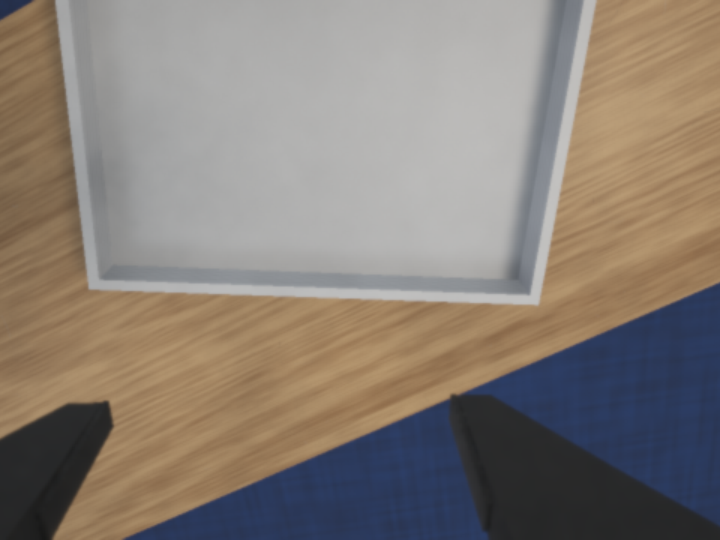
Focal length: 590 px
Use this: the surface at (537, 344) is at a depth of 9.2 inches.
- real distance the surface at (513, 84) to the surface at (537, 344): 4 inches.
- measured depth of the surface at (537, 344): 9.2 inches.
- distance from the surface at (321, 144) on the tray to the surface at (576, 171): 3.6 inches.
